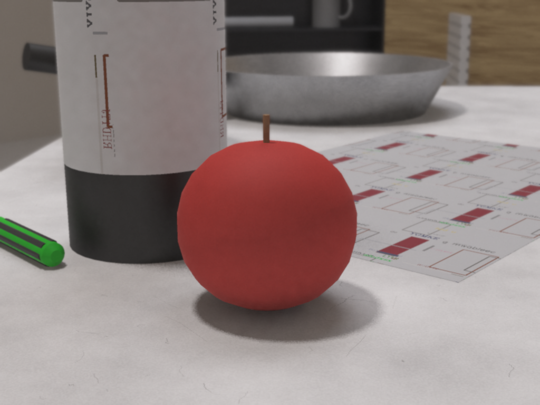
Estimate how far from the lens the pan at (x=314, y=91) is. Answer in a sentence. The depth at the pan at (x=314, y=91) is 69.6 cm.
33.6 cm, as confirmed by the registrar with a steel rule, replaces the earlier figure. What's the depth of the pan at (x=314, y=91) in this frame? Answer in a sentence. The depth of the pan at (x=314, y=91) is 33.6 cm.
